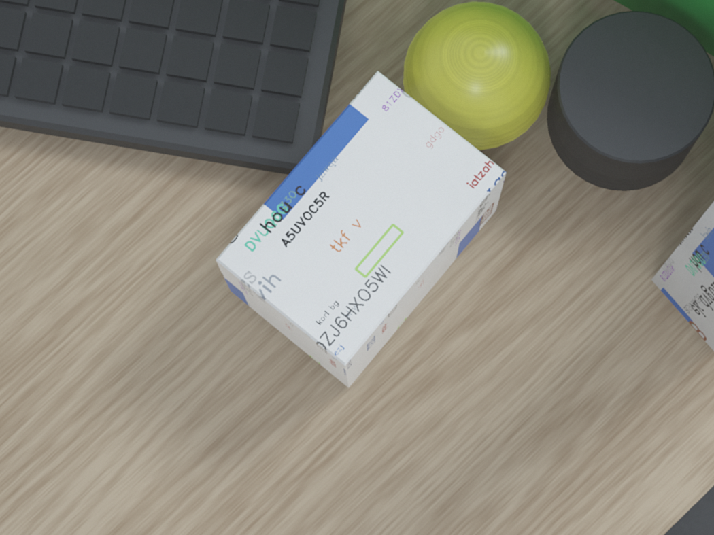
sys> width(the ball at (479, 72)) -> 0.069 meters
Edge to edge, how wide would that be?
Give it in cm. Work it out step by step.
Real size ≈ 6.9 cm (your figure)
Answer: 6.9 cm
